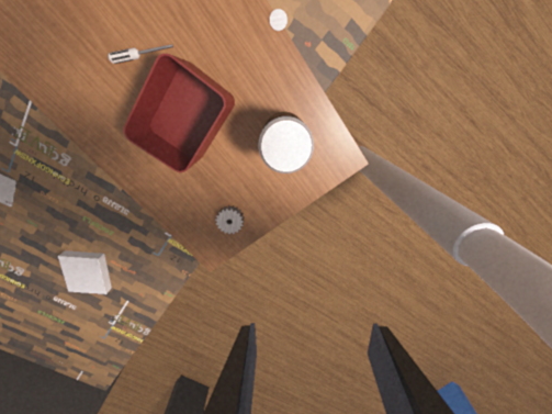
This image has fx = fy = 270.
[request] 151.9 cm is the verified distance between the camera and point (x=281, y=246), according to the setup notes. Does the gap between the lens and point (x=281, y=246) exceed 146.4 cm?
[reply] yes
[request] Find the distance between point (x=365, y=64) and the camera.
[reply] roughly 119.2 cm
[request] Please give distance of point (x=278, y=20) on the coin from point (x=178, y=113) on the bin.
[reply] roughly 20.4 cm
